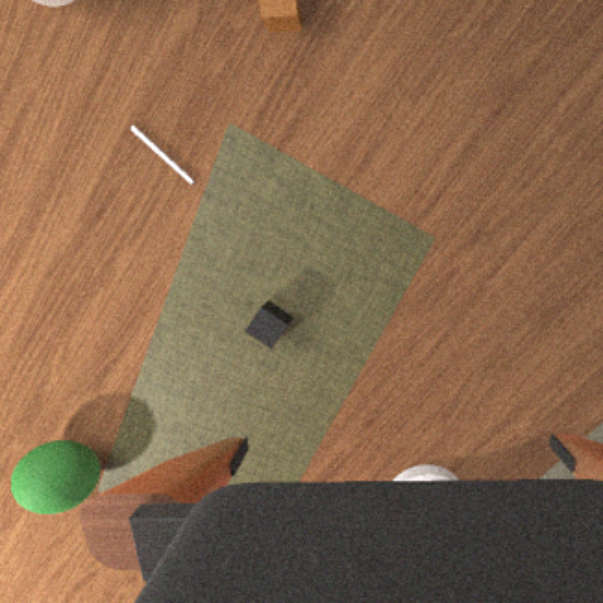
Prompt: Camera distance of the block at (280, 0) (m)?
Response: 0.324 m.

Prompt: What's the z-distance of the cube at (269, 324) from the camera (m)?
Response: 0.375 m.

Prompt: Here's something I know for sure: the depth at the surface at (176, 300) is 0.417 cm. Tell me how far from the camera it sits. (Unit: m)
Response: Roughly 0.417 m. The 0.417 cm figure must have the wrong number or unit.

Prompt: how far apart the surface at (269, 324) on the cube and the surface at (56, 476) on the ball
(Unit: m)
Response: 0.257 m.

